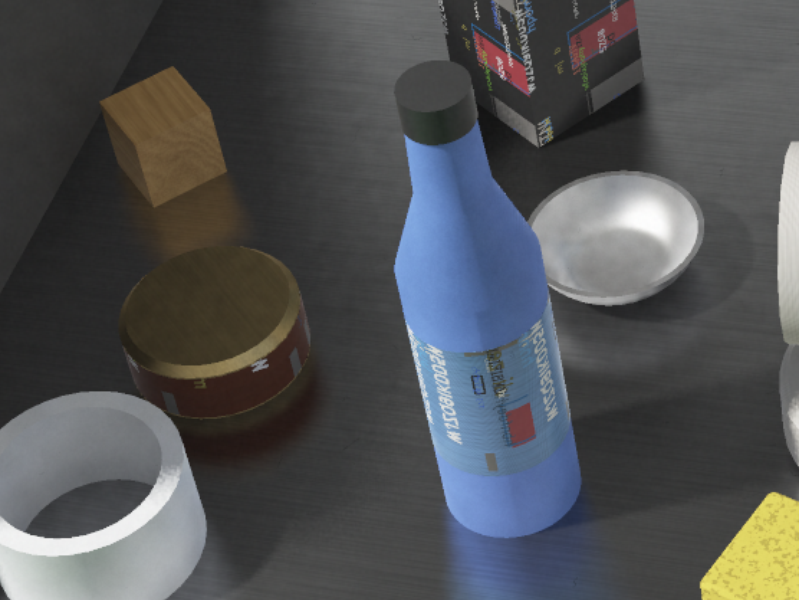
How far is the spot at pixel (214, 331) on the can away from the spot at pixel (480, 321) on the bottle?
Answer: ~0.2 m
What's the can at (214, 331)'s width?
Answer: ~0.08 m
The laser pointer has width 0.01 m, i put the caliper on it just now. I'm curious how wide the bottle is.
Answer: ~0.06 m
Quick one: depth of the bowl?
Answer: ~1.41 m
